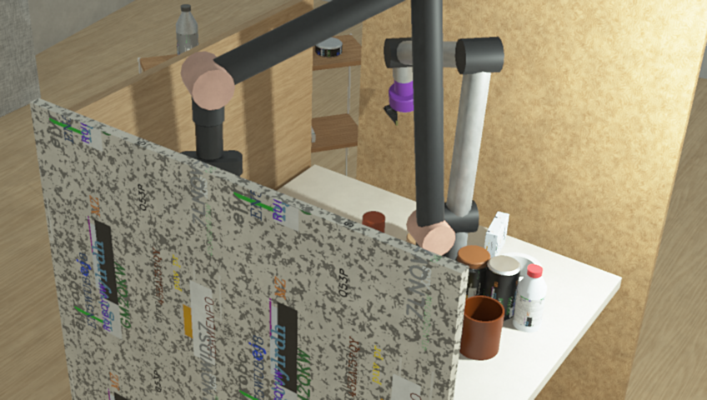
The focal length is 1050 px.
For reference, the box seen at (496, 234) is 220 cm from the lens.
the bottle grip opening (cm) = 5
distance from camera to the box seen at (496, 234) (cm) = 220
